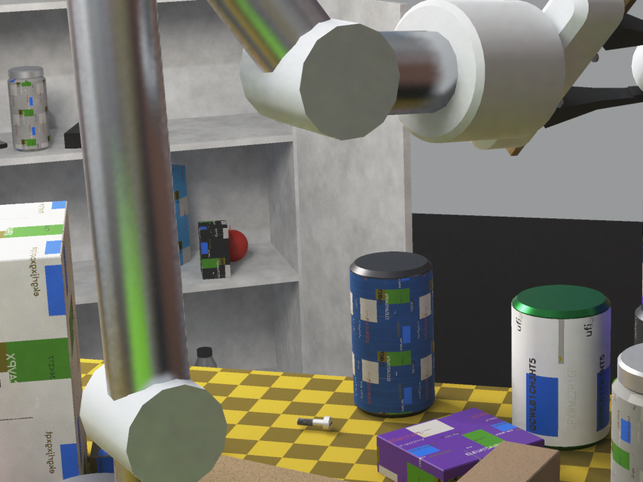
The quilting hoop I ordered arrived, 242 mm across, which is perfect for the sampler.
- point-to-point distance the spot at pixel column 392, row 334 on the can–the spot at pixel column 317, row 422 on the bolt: 91 mm
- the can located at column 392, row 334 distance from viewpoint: 1226 mm
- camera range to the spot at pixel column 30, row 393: 1025 mm
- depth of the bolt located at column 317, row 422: 1227 mm
